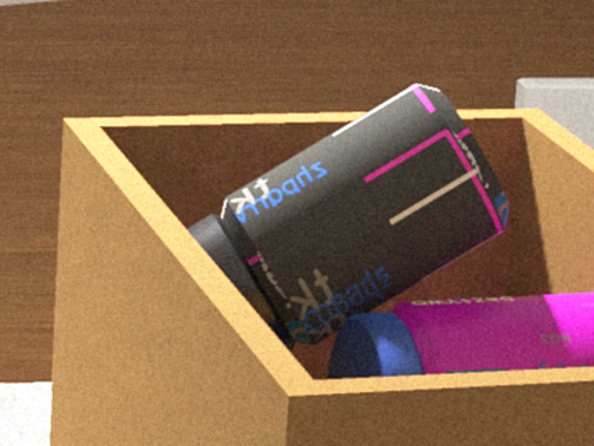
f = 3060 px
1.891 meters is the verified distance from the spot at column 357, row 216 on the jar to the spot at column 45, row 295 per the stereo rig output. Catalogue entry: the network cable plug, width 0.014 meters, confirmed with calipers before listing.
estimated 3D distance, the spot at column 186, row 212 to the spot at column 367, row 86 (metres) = 2.532
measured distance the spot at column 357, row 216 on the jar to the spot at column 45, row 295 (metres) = 1.891
